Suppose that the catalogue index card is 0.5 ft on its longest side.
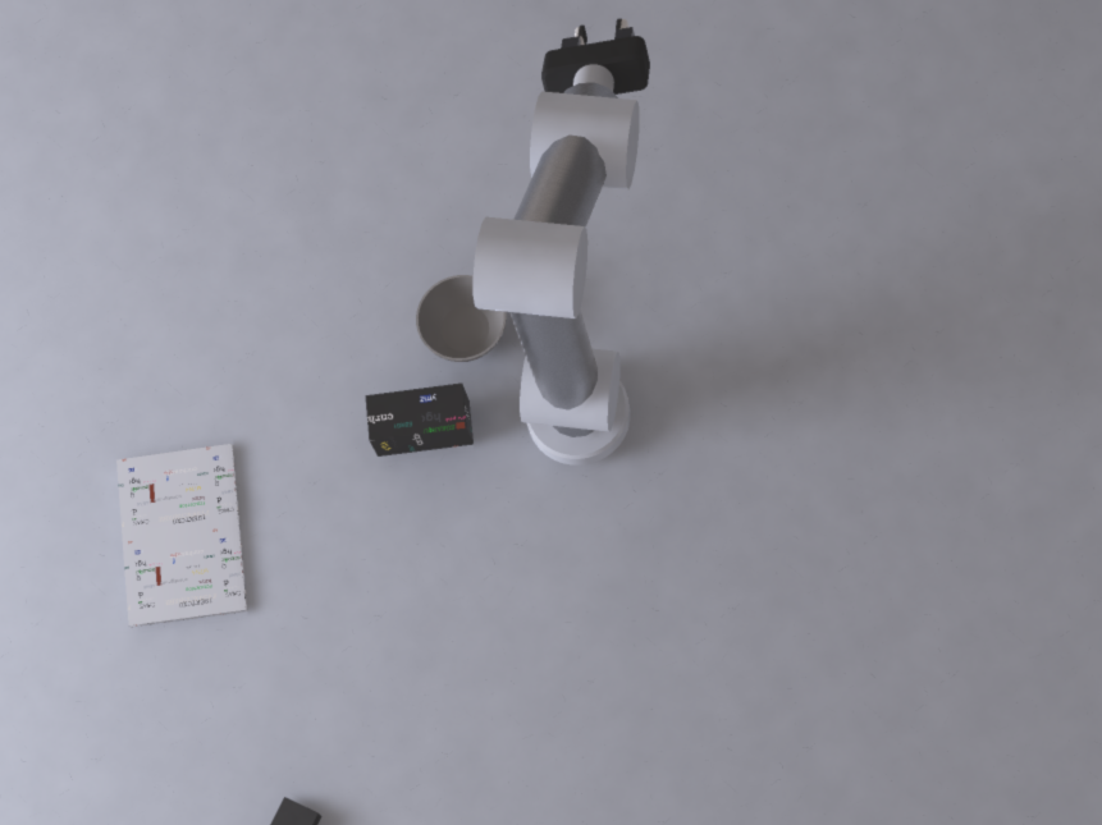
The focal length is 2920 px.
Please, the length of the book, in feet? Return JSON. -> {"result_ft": 0.7}
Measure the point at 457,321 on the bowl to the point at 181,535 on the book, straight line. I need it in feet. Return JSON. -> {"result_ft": 1.5}
